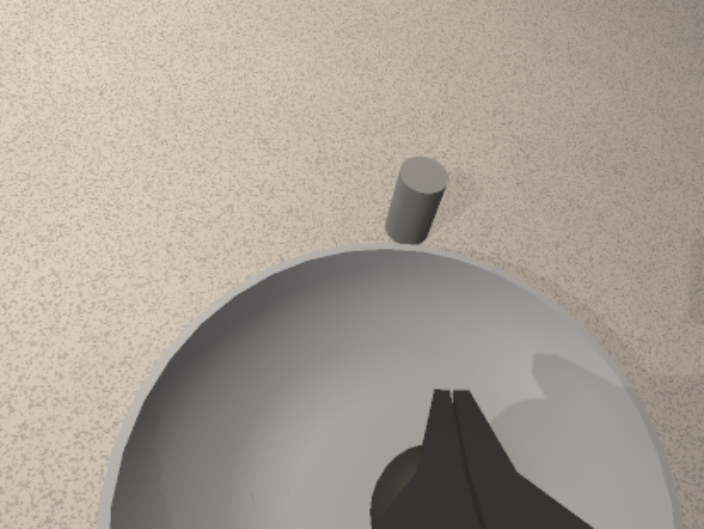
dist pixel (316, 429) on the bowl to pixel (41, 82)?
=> 21.1 cm.
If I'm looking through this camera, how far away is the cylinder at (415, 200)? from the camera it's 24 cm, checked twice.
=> 24 cm.
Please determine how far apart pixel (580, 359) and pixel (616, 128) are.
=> 18.4 cm.
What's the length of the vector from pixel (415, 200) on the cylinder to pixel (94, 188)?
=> 13.7 cm.
